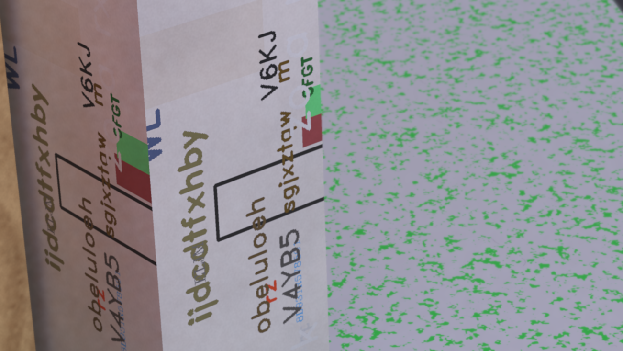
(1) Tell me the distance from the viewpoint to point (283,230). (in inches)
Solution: Looks like 24.9 inches.
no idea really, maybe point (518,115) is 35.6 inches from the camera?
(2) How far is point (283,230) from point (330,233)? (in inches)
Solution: Around 5.5 inches.
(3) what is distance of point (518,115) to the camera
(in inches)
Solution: 34.2 inches, roughly.
